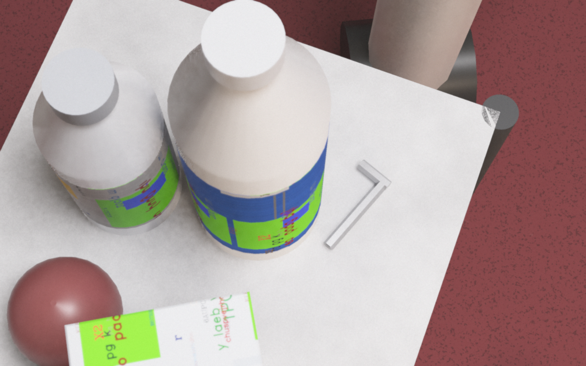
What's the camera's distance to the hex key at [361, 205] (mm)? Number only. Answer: 570
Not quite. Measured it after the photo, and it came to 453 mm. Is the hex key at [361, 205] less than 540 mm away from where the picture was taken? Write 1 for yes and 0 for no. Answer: 1
